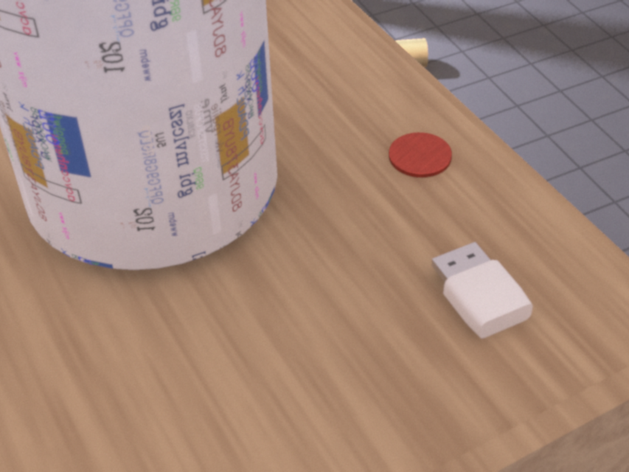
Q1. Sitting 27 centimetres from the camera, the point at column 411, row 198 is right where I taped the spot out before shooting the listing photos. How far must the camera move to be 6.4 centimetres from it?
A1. Going by the figure you gave, it's 20.6 centimetres.

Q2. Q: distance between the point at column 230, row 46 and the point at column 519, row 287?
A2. 8.7 centimetres

